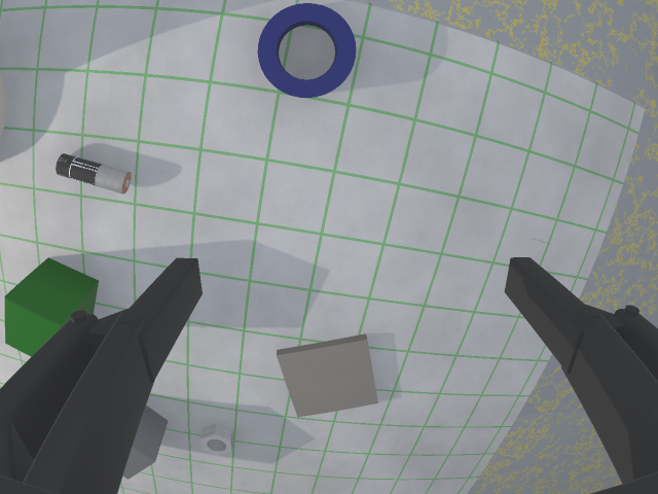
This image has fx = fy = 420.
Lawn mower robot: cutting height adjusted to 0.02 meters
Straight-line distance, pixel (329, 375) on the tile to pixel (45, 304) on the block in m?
0.204
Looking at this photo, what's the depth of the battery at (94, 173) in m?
0.223
